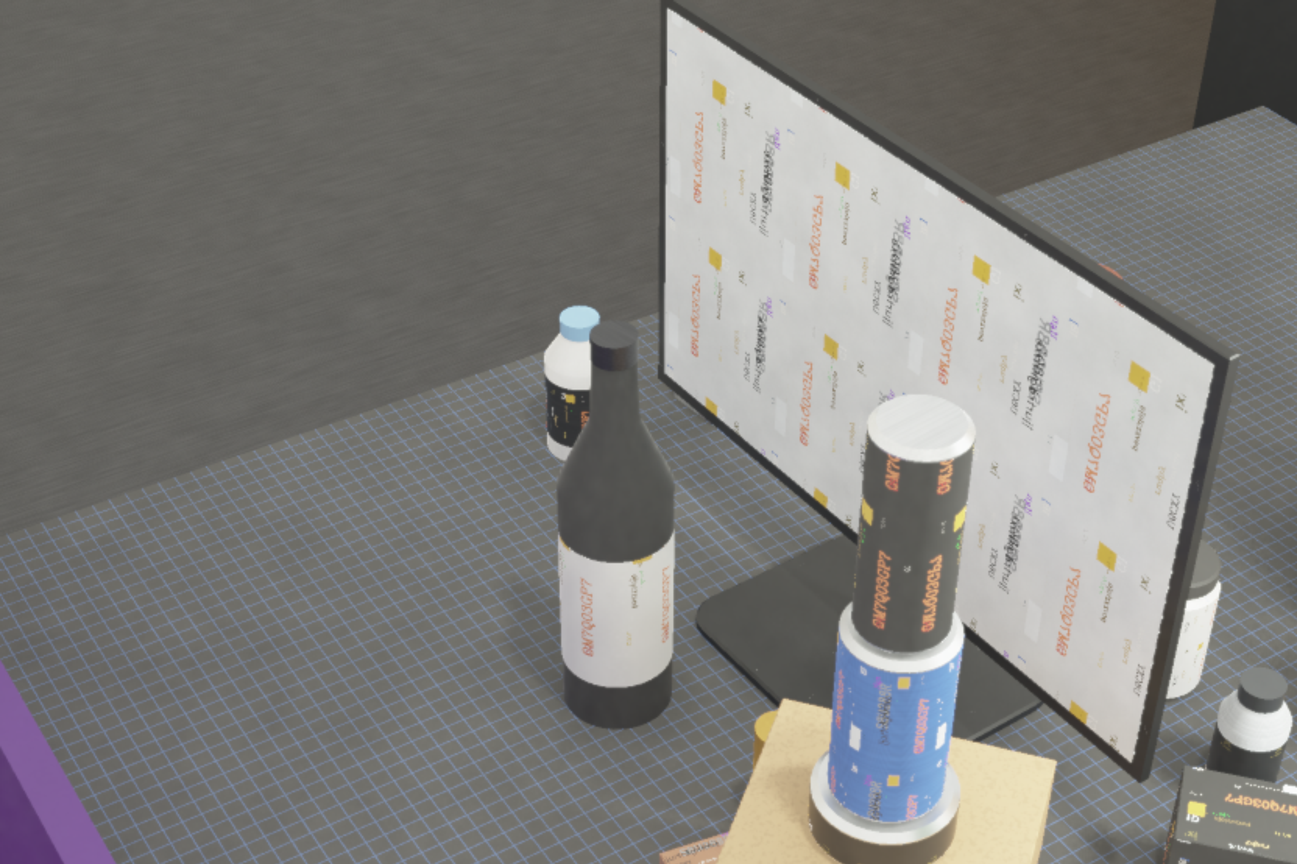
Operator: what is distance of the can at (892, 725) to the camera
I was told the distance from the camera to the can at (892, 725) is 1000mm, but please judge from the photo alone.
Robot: 1120mm
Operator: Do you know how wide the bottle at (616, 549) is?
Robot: 73mm
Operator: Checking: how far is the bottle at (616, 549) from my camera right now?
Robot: 1350mm
